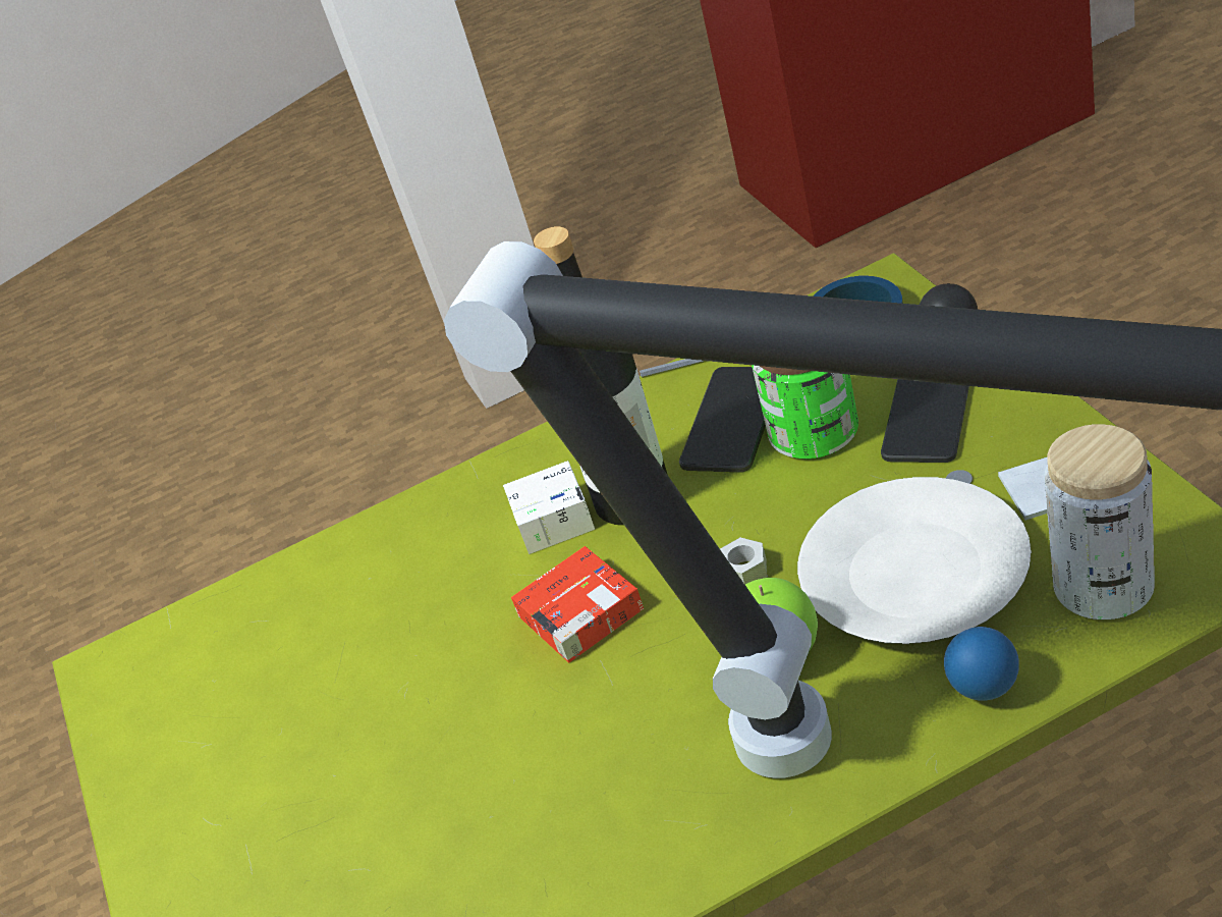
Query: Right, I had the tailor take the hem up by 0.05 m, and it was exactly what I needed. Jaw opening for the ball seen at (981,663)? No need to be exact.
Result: 0.06 m.
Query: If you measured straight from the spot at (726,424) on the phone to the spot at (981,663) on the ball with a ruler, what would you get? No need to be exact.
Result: 0.43 m.
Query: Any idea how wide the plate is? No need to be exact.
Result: 0.19 m.
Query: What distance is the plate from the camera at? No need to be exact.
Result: 1.35 m.
